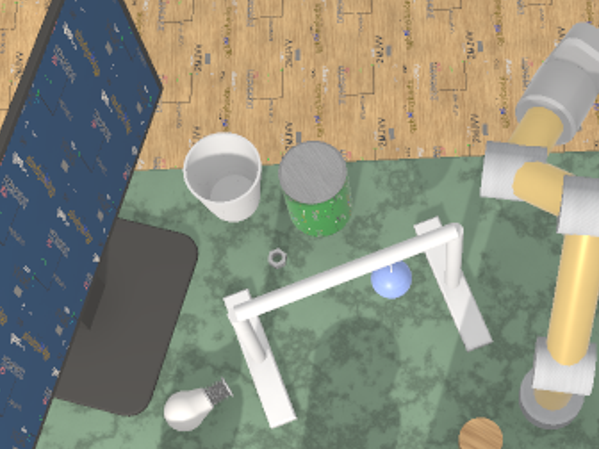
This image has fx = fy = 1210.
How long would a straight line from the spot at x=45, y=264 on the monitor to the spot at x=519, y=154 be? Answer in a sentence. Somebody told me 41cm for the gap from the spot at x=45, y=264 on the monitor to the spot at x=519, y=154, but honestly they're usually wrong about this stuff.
The spot at x=45, y=264 on the monitor and the spot at x=519, y=154 are 46.5cm apart.

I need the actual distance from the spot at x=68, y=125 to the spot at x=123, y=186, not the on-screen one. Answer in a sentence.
A string stretched from the spot at x=68, y=125 to the spot at x=123, y=186 would measure 19.1cm.

